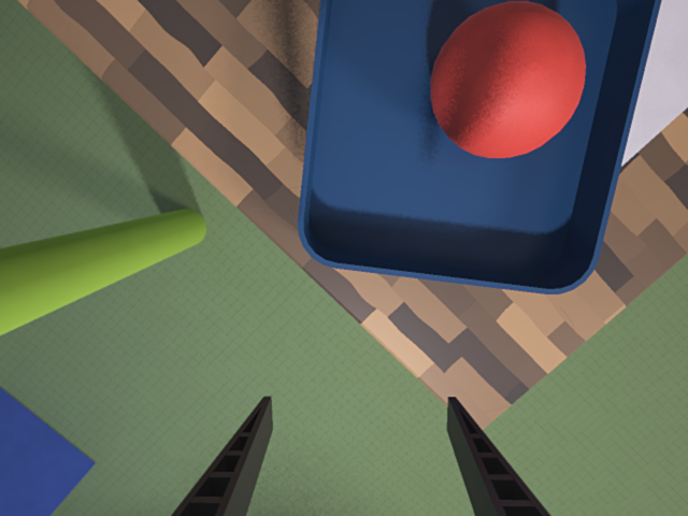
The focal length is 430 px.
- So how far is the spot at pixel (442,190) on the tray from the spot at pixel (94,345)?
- 1.134 m
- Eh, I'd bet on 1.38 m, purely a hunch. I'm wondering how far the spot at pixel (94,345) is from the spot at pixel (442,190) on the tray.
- 1.134 m
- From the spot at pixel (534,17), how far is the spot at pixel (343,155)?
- 0.109 m
